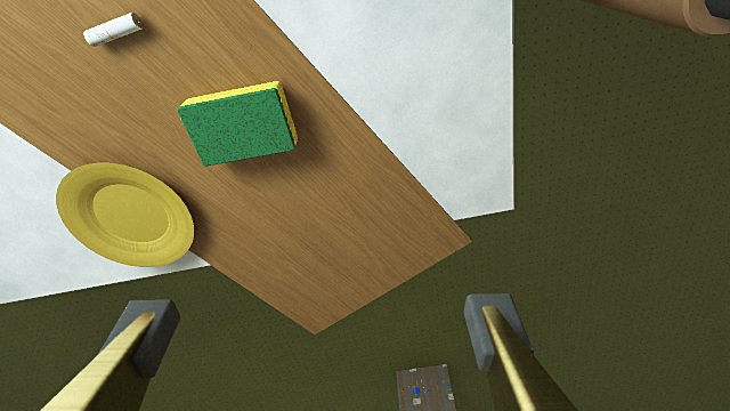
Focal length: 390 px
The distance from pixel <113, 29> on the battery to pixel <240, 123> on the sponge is 0.13 metres.
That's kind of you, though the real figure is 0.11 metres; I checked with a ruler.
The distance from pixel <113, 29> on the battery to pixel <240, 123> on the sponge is 0.11 metres.
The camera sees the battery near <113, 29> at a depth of 0.29 metres.
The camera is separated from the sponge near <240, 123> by 0.32 metres.
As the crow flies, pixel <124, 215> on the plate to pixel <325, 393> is 1.66 metres.
